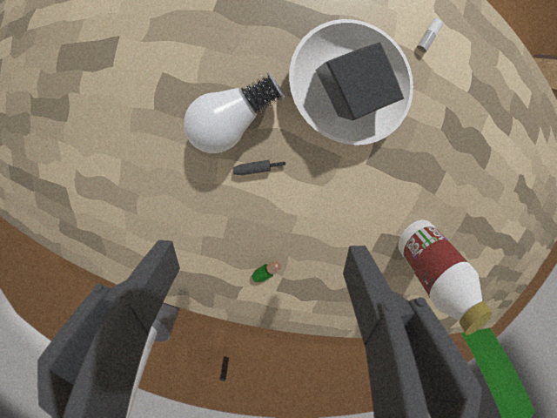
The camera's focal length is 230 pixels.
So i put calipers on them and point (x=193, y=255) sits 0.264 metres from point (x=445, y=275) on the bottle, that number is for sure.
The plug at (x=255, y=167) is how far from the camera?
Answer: approximately 0.192 metres
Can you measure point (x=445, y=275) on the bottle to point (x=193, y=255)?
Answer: 0.264 metres
